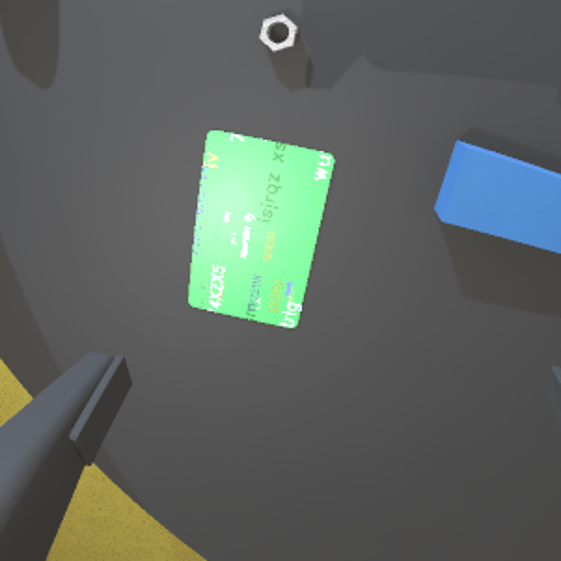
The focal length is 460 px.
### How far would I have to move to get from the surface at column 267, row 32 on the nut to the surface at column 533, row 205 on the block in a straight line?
They're about 0.126 m apart.

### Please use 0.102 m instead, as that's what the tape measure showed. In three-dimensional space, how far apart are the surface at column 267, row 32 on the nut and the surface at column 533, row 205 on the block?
You said it's 0.102 m.

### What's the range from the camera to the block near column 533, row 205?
The camera is 0.132 m from the block near column 533, row 205.

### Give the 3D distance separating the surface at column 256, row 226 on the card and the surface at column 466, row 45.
It comes to 0.094 m.

